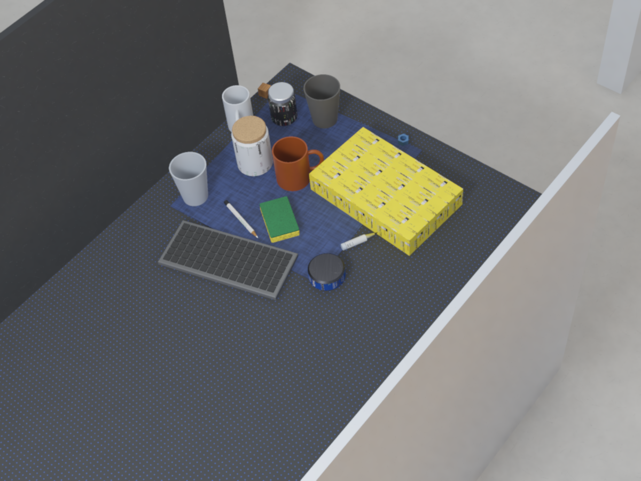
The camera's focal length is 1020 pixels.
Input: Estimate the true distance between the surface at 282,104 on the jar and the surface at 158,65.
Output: ~1.3 feet
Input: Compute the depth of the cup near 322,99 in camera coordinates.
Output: Estimated at 8.6 feet.
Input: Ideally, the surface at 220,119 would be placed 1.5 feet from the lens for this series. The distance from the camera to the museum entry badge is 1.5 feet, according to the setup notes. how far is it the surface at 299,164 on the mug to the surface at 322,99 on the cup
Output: About 0.9 feet apart.
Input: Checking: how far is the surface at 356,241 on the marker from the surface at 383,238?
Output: Around 0.2 feet, point to point.
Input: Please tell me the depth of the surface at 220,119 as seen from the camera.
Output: 10.1 feet.
